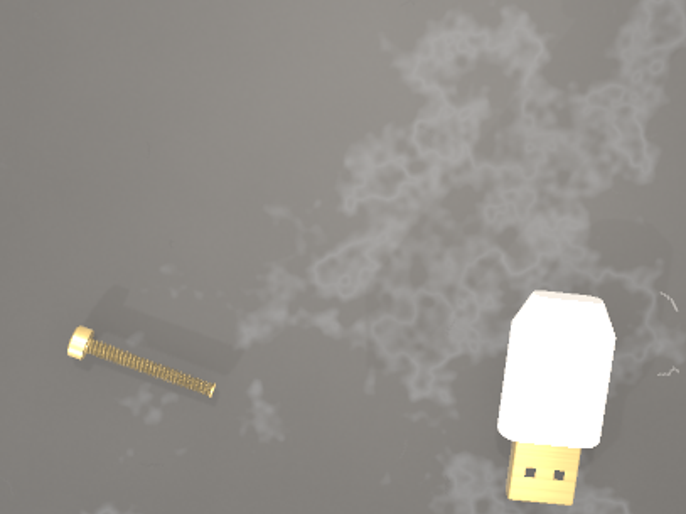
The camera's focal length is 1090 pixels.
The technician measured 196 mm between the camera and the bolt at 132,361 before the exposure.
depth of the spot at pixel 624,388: 198 mm
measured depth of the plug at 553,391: 189 mm
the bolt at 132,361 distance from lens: 196 mm
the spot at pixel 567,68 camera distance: 189 mm
